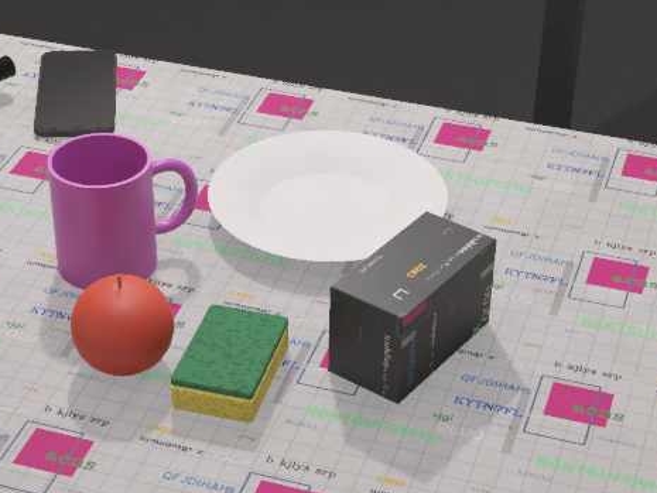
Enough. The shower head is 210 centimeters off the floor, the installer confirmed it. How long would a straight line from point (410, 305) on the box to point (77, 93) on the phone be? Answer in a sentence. The distance from point (410, 305) on the box to point (77, 93) on the phone is 48.5 centimeters.
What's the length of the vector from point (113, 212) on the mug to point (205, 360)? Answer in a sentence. Between point (113, 212) on the mug and point (205, 360), the distance is 14.3 centimeters.
